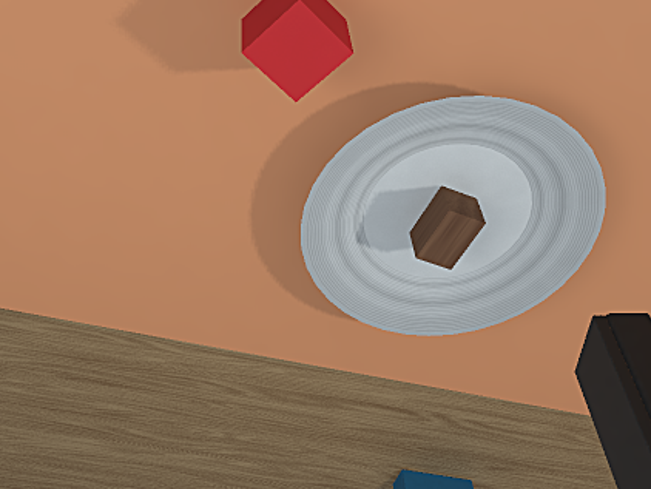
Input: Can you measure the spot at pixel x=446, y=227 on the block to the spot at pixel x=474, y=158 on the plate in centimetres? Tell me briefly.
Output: They're about 4.3cm apart.
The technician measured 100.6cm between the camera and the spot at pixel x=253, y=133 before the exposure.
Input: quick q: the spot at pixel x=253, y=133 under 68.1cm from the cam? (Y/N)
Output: N
